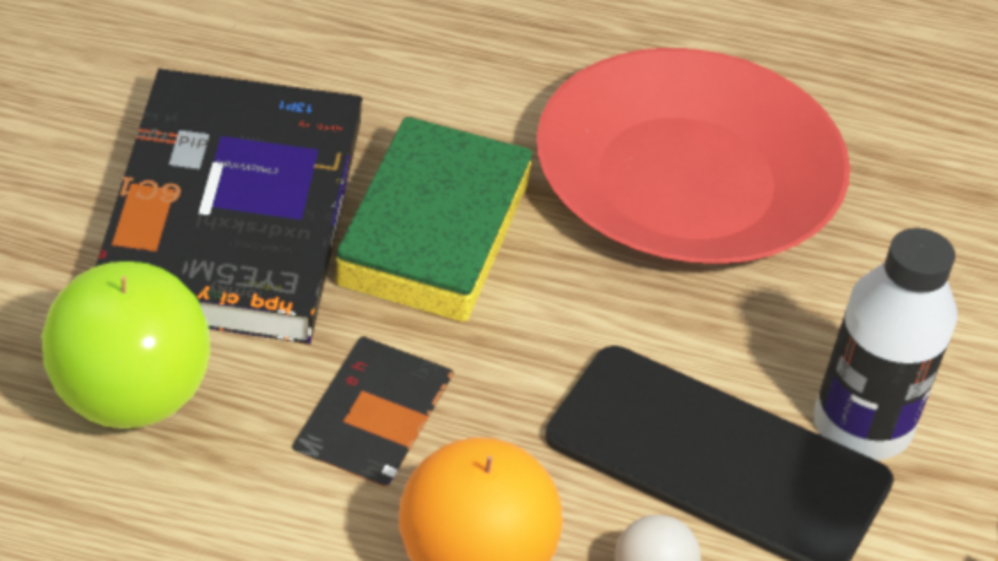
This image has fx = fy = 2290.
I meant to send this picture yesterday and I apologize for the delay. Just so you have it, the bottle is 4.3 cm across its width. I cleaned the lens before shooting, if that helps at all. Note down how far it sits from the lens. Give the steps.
Real size = 4.3 cm (given)
Edge pixels: (842, 322), (942, 358)
Size in the image = sqrt((942 - 842)^2 + (358 - 322)^2) = 106 px
Depth = focal length * real size / size in the image = 2290 * 4.3 / 106 = 92.9 cm
